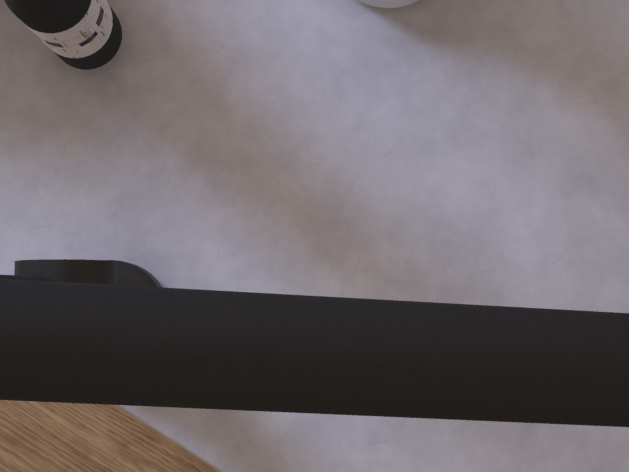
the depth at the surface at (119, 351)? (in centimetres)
41.8 centimetres
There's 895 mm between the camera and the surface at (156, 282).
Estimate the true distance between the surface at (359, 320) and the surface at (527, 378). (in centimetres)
8.2 centimetres
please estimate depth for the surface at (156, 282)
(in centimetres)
89.5 centimetres
